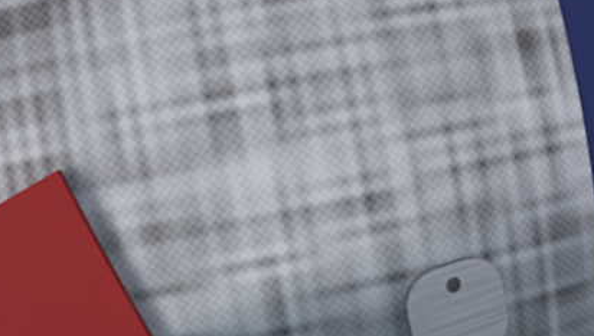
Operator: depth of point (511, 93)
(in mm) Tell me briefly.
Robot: Close to 150 millimetres.
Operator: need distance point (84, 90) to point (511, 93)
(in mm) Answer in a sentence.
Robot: I'd say 107 millimetres.
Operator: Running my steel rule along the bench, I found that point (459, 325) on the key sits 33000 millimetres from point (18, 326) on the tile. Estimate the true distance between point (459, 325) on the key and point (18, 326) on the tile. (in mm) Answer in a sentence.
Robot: I think there's been a mix-up: it looks like 108 millimetres, not 33000 millimetres.
